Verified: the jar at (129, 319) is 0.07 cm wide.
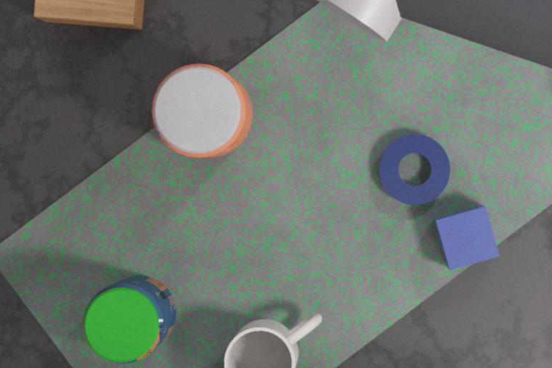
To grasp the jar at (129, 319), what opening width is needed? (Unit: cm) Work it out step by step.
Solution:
0.07 cm can't be right, so I'll go by the picture.
Depth ≈ 163.8 cm
Opposite edges: (112, 284), (147, 354)
Span in pixels = √((147 − 112)² + (354 − 284)²) = 78 px
Focal length ≈ 1800 px
Physical span = depth × span in pixels ÷ focal length = 163.8 × 78 ÷ 1800 = 7.1 cm
